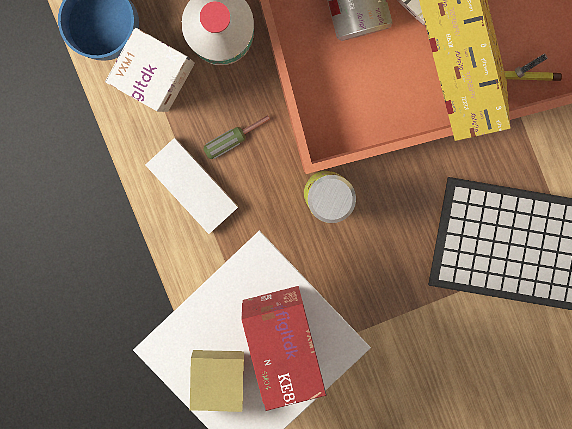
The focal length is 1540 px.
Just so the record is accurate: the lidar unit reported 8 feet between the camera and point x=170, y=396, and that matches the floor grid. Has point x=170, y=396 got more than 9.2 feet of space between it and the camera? no
